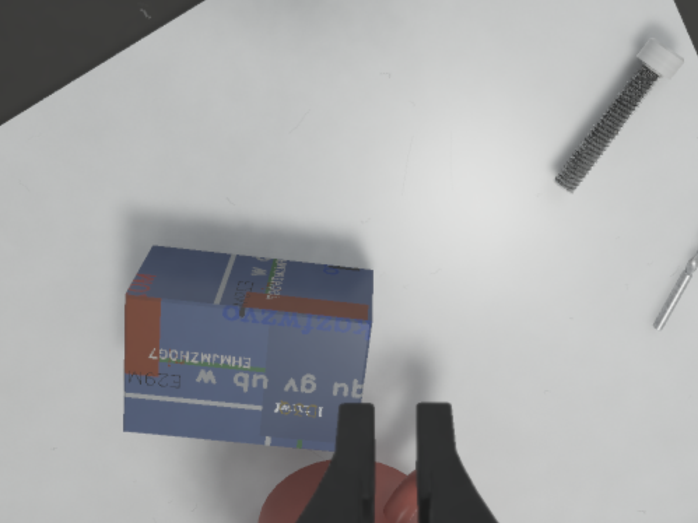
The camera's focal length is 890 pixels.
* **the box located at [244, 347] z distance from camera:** 26.9 centimeters
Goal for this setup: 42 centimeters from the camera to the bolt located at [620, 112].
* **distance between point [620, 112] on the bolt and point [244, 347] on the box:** 13.3 centimeters
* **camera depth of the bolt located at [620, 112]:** 26.2 centimeters
